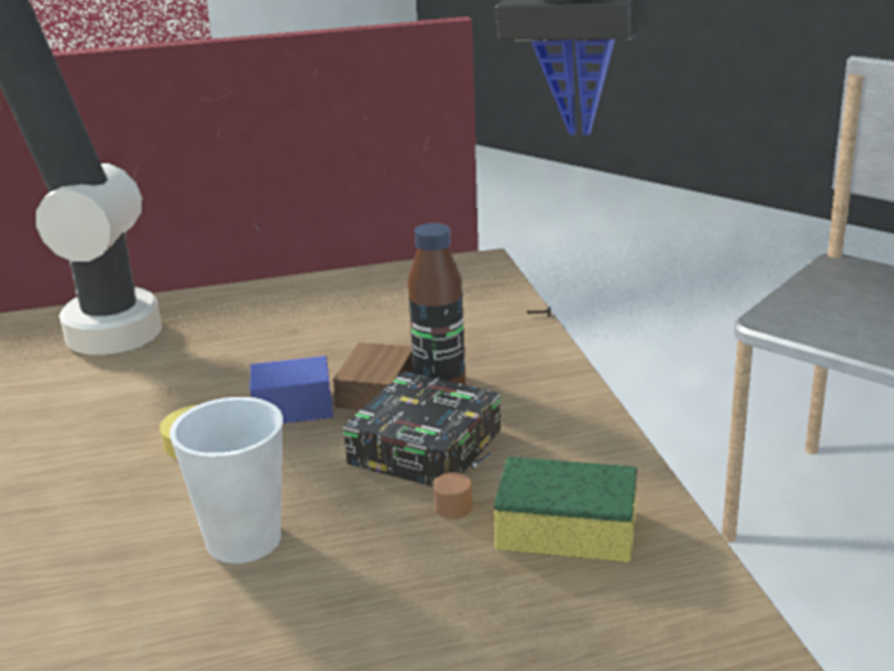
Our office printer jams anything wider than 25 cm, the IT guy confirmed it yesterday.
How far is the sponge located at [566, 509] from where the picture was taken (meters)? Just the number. 0.767
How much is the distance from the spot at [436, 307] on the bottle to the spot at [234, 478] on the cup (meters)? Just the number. 0.268
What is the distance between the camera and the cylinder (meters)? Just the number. 0.818
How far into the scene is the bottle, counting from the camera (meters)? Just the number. 0.953
